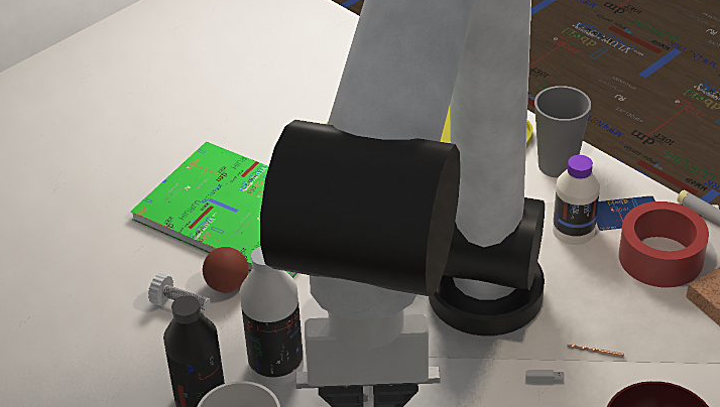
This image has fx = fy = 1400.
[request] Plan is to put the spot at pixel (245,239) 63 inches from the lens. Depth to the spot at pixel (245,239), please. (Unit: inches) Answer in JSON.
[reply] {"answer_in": 70}
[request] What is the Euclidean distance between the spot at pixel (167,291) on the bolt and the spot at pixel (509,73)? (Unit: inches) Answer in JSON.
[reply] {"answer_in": 21.5}
